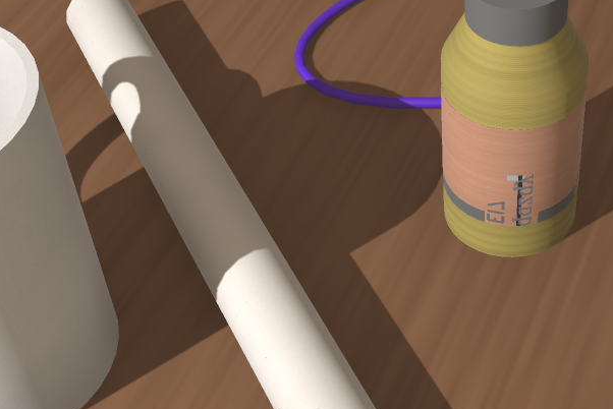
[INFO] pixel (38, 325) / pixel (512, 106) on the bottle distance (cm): 14.5
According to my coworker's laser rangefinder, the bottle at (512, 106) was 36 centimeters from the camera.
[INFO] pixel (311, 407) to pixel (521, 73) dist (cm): 11.2
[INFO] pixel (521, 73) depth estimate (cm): 35.6
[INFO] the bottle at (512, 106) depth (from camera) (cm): 36
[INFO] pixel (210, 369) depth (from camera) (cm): 38.8
